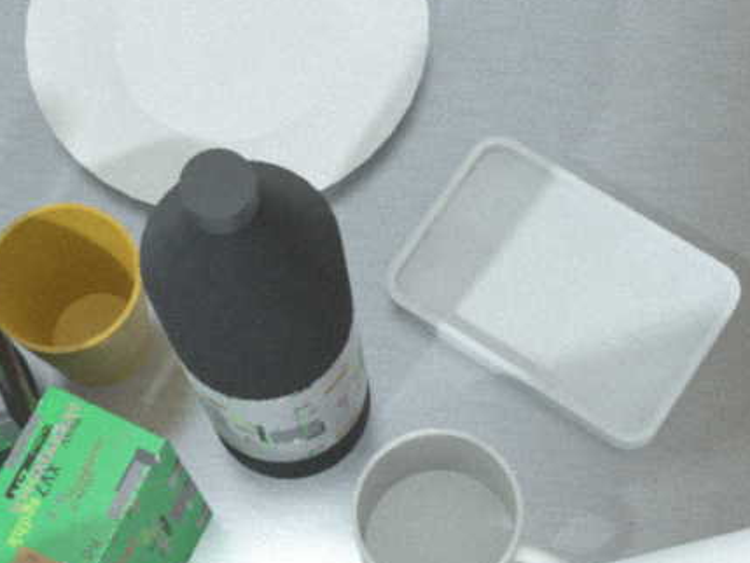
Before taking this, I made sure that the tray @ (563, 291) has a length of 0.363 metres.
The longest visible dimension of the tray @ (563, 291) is 0.363 metres.
